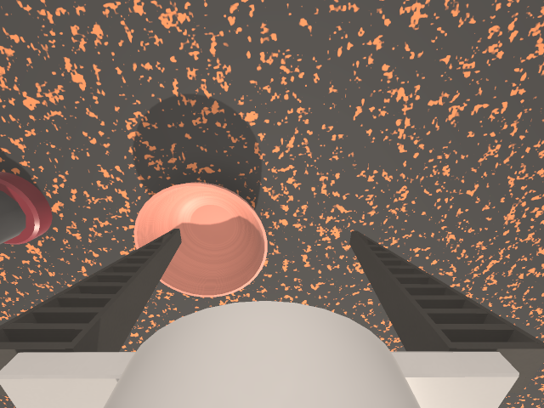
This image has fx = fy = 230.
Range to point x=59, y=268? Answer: 322 mm
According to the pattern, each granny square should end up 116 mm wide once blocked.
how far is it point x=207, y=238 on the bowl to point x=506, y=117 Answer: 375 mm
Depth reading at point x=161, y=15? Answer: 215 mm
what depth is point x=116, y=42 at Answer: 223 mm
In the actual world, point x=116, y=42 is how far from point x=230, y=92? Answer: 117 mm
